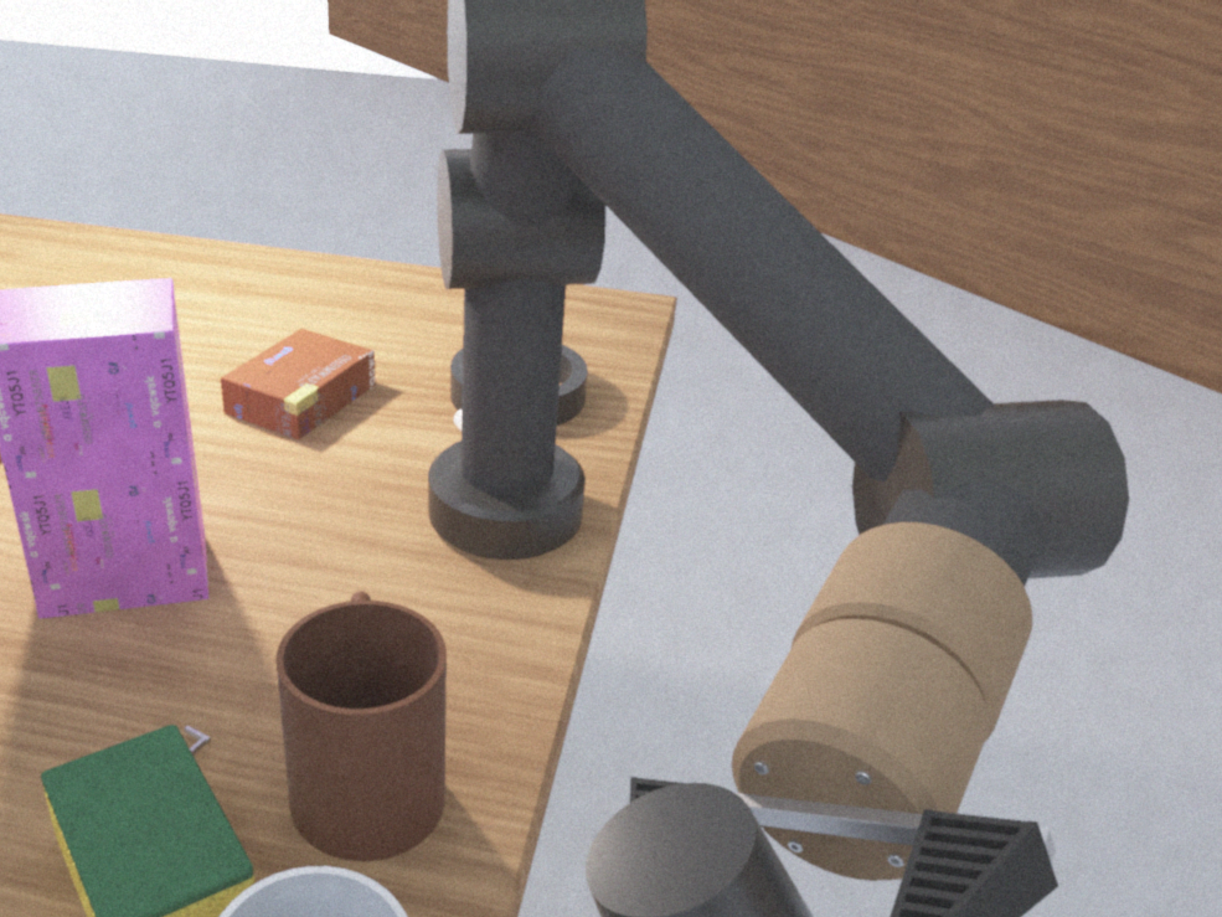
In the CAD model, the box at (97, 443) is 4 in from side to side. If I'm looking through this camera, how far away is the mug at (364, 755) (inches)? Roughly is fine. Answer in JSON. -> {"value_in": 21}
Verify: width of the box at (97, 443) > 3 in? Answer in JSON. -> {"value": true}
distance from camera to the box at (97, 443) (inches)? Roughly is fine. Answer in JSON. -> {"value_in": 26}
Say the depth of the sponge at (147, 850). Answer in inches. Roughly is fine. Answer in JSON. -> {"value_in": 21}
